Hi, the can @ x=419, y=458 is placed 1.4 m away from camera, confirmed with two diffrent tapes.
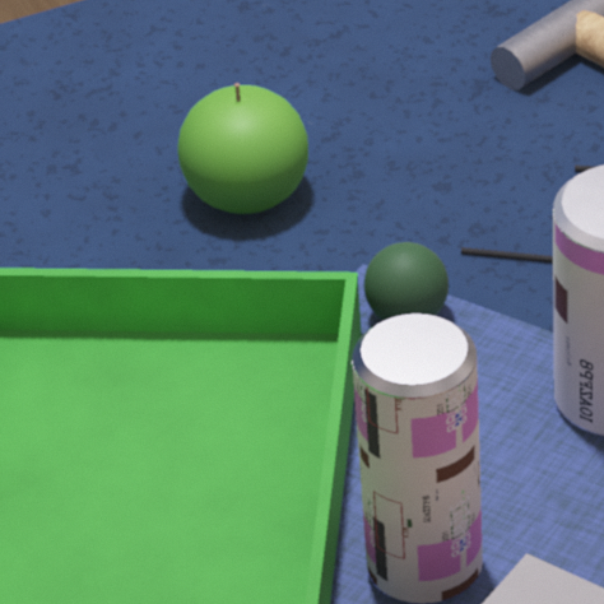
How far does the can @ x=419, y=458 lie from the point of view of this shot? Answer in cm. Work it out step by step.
Depth = 140.0 cm (from the question)
Answer: 140.0 cm
